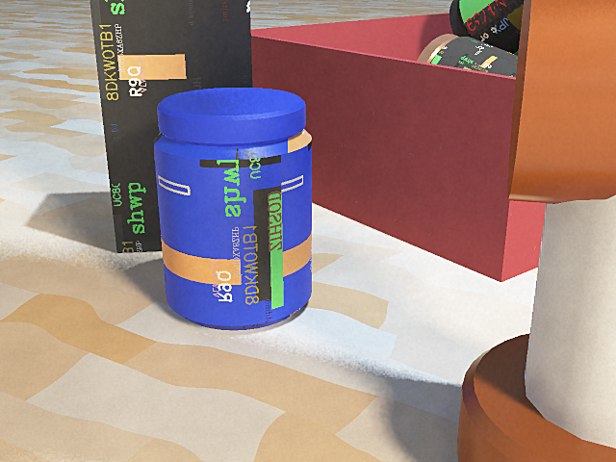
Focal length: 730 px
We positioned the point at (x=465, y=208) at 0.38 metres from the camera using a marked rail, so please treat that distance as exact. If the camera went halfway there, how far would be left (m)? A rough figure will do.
0.19

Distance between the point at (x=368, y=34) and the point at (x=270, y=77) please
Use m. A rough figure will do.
0.14

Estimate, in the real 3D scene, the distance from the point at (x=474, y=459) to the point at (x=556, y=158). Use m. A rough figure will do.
0.1

